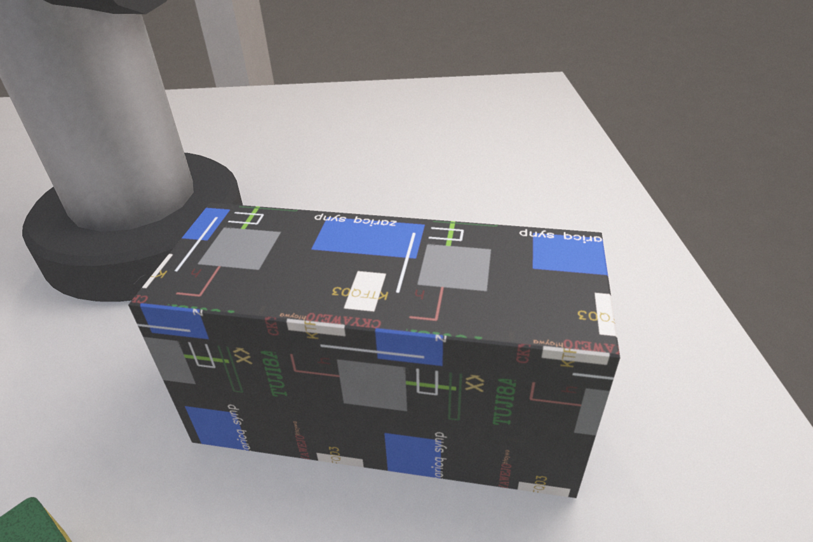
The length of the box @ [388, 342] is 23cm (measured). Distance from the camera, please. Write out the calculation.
Real size = 23.0 cm (as stated)
Edge pixels: (132, 300), (616, 369)
Apparent size = √((616 - 132)² + (369 - 300)²) = 489 px
Focal length ≈ 570 px
Distance = focal length · real size / apparent size = 570 · 23.0 / 489 = 26.8 cm
